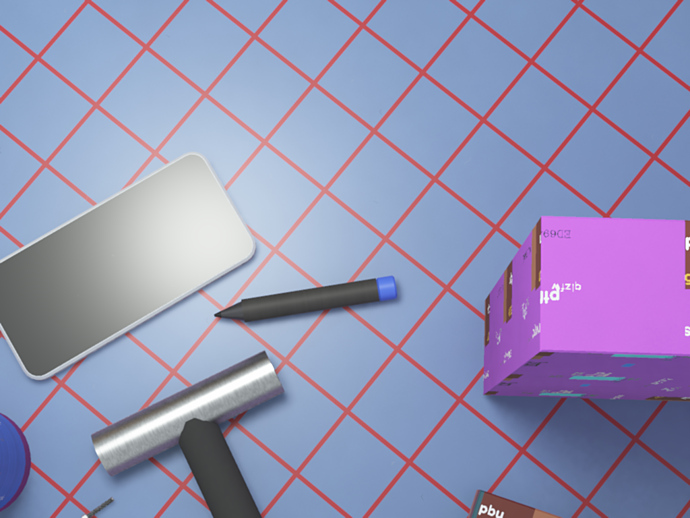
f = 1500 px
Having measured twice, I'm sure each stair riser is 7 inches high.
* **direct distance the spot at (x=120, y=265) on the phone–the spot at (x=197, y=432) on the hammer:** 4 inches.
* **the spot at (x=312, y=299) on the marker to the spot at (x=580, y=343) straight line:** 11 inches.
